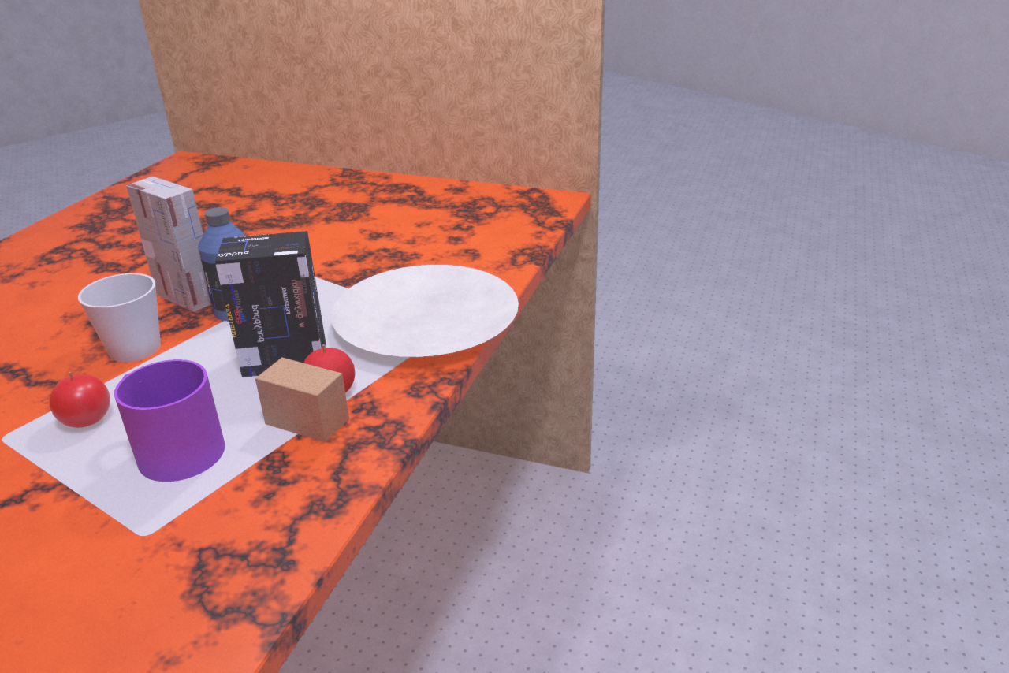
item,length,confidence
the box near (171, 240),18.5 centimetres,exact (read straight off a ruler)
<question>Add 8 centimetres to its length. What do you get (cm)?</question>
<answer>26.5 centimetres</answer>
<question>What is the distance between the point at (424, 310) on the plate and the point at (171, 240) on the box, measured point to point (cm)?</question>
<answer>about 34.7 centimetres</answer>
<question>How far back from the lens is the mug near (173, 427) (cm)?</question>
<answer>about 82.9 centimetres</answer>
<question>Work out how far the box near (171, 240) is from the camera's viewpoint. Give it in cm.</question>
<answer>about 111.4 centimetres</answer>
